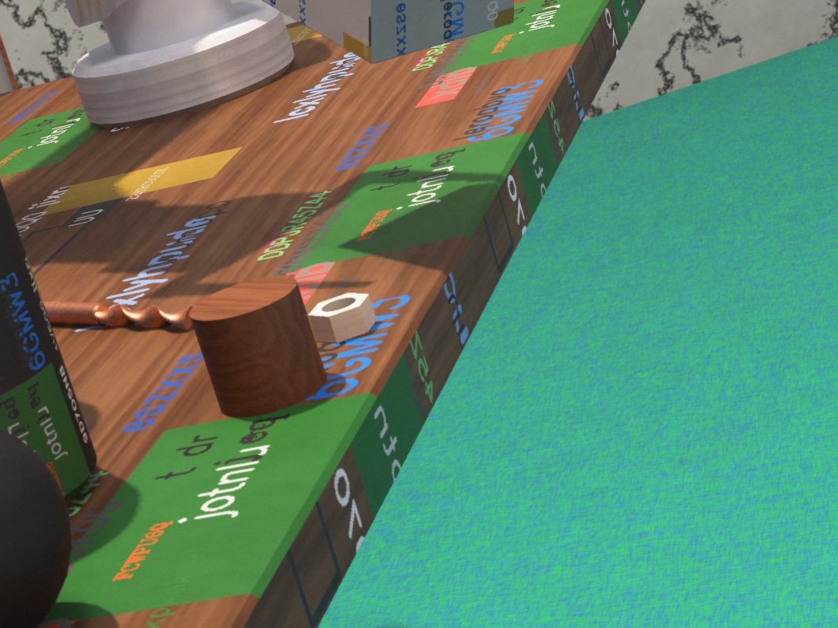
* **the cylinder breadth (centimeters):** 3.6
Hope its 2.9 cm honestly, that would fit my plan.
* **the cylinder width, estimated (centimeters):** 3.6
